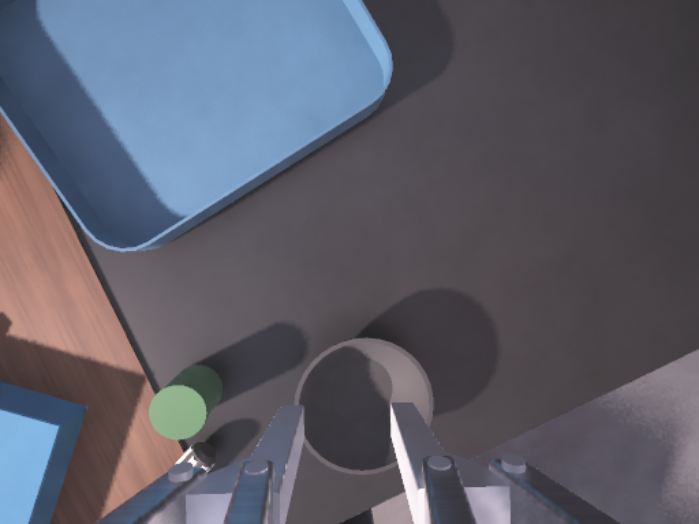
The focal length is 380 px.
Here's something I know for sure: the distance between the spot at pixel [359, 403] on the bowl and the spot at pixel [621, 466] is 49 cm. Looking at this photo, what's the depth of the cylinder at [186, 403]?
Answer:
19.3 cm
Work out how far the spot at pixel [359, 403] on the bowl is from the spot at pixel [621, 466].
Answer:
49 cm
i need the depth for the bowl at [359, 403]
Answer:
22.8 cm
